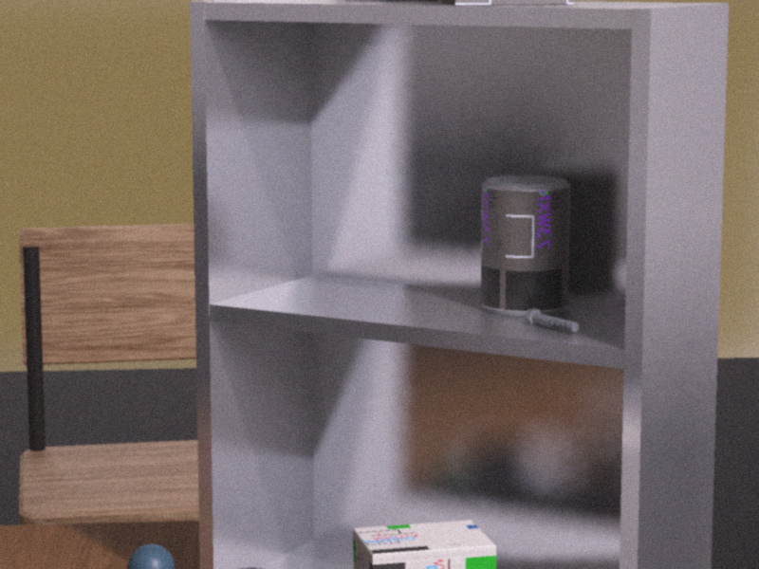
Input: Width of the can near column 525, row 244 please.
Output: Around 0.07 m across.
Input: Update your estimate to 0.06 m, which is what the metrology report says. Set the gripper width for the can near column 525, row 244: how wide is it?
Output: 0.06 m
